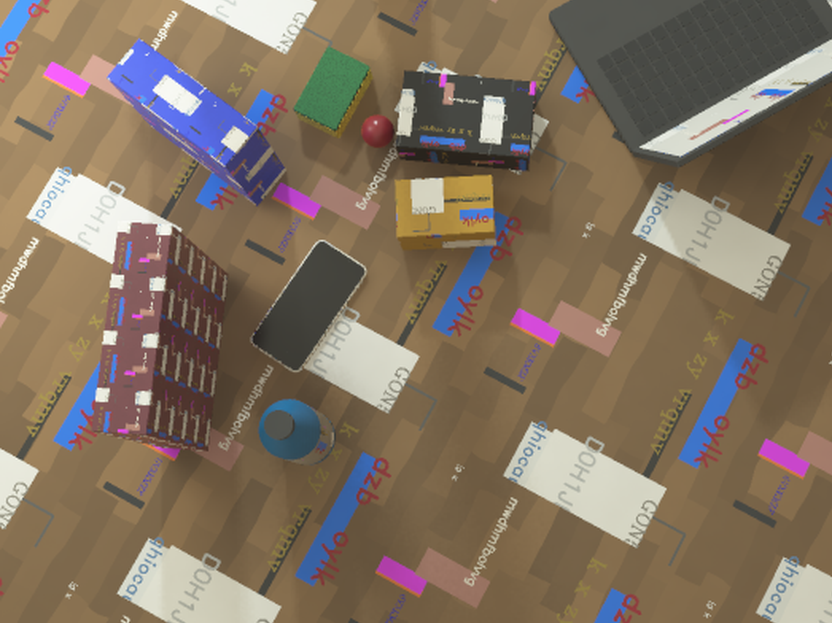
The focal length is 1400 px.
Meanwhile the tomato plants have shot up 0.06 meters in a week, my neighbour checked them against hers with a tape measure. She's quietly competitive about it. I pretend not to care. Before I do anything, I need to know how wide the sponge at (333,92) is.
0.06 meters.
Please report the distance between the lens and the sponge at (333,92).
1.68 meters.
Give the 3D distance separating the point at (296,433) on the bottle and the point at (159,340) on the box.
0.18 meters.
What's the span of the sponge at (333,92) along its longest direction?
0.09 meters.
